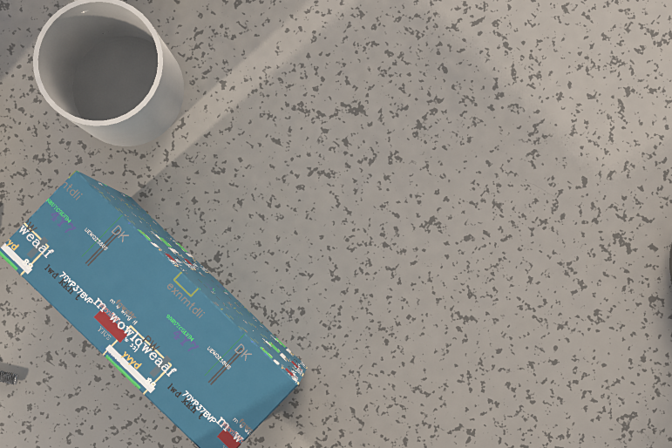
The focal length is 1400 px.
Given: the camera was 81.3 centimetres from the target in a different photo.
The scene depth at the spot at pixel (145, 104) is 83.4 centimetres.
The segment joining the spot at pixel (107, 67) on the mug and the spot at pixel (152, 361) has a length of 27.5 centimetres.
